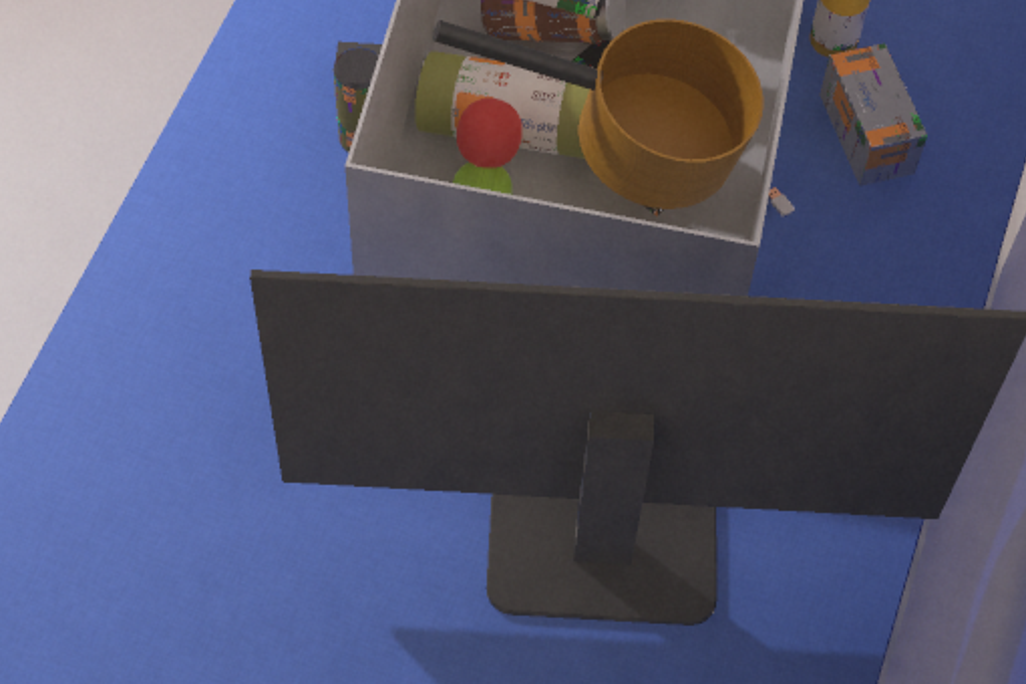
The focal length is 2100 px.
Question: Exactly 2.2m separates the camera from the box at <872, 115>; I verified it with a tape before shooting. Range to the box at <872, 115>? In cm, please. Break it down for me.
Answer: Depth ~ 220.0 cm (from the question)
There's nothing to calculate: the depth is 220.0 cm.
